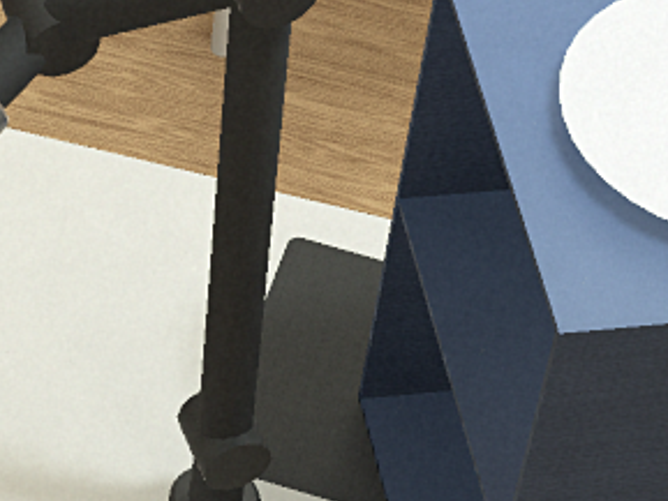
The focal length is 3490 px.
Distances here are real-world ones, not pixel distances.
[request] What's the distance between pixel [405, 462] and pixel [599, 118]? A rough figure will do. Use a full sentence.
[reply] The segment joining pixel [405, 462] and pixel [599, 118] has a length of 0.5 m.
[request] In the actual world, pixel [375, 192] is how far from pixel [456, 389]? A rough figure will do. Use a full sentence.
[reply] Pixel [375, 192] and pixel [456, 389] are 1.4 m apart.
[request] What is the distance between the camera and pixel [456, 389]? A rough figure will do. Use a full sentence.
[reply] The depth at pixel [456, 389] is 2.4 m.
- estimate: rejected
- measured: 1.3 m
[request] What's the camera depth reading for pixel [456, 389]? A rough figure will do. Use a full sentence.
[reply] The distance from the camera to pixel [456, 389] is 1.3 m.
